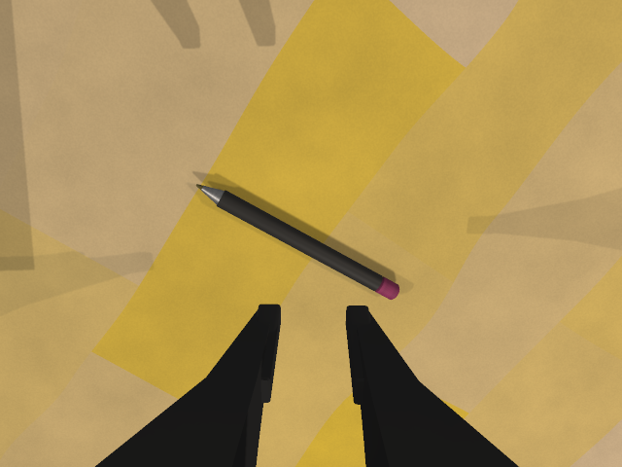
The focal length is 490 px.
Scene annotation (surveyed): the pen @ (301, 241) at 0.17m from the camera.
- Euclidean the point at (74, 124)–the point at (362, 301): 0.117m
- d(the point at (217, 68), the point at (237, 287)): 0.077m
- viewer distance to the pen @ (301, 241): 0.17m
